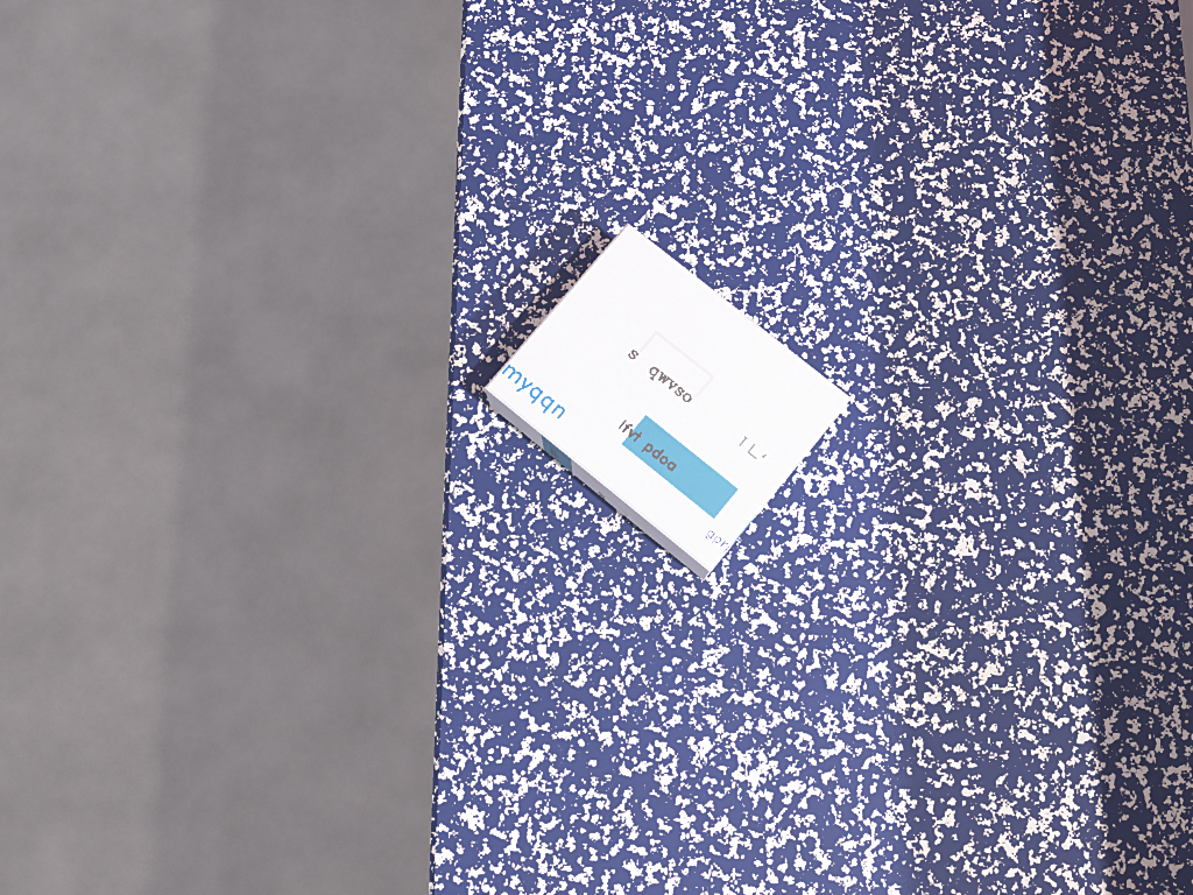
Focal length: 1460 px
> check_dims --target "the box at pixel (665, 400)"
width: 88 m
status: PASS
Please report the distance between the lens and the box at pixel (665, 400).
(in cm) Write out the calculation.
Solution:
88 m can't be right, so I'll go by the picture.
Actual span ≈ 8.8 cm
Opposite edges: (554, 307), (776, 488)
Apparent span = sqrt((776 - 554)^2 + (488 - 307)^2) = 286 px
Distance = focal length * actual span / apparent span = 1460 * 8.8 / 286 = 44.9 cm
